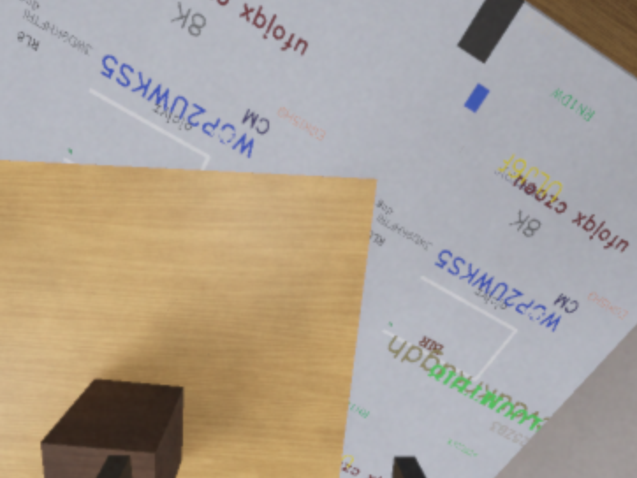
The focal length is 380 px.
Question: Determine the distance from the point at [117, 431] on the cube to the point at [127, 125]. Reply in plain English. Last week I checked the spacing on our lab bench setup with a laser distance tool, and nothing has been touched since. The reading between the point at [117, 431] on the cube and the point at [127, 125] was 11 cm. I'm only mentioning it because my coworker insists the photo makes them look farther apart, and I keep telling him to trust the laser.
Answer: From the point at [117, 431] on the cube to the point at [127, 125] it is 11 cm.

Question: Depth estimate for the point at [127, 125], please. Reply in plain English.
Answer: The point at [127, 125] is at a depth of 13.1 cm.

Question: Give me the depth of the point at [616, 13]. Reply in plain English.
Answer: The point at [616, 13] is at a depth of 74.5 cm.

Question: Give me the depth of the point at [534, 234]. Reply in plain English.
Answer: Measured from the camera, the point at [534, 234] is 15.5 cm away.

